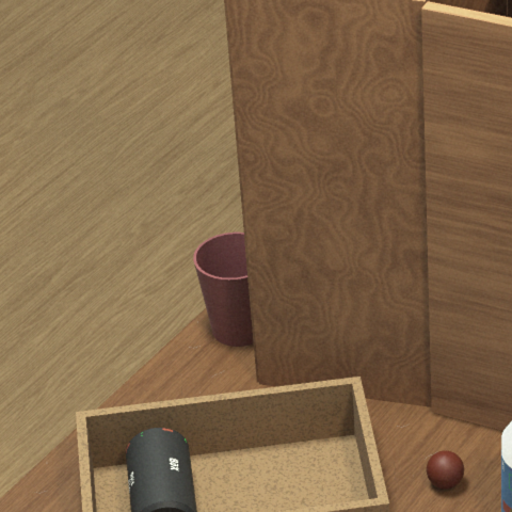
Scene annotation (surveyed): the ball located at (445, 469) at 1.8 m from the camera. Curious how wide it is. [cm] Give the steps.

Depth ≈ 180.0 cm (your figure)
Opposite edges: (427, 469), (463, 469)
Span in pixels = 463 - 427 = 36 px
Focal length ≈ 2230 px
Physical span = depth · span in pixels / focal length = 180.0 · 36 / 2230 = 2.9 cm
